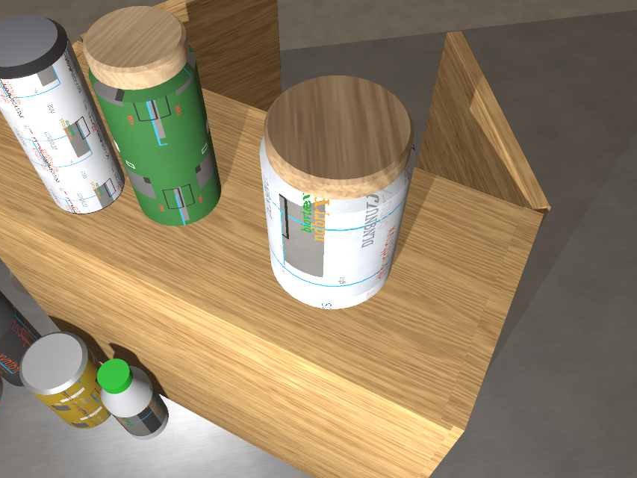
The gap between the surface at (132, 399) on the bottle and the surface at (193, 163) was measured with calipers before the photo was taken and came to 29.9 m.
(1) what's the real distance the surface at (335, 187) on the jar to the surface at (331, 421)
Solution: 22.7 cm
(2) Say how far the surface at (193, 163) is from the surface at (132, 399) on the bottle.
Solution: Roughly 29.9 cm. The 29.9 m figure must have the wrong number or unit.
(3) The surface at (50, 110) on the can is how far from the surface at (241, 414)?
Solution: 33.9 cm
